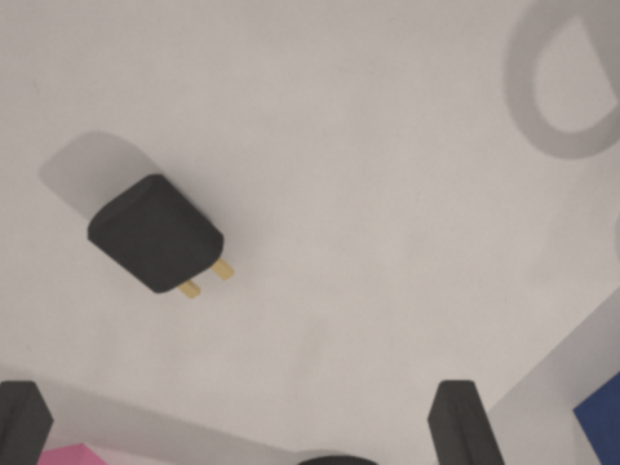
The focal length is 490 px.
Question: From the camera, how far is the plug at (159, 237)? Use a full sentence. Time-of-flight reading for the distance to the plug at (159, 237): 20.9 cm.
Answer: Measured from the camera, the plug at (159, 237) is 20.9 cm away.

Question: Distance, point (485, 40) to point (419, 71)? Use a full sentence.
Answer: From point (485, 40) to point (419, 71) it is 2.6 cm.

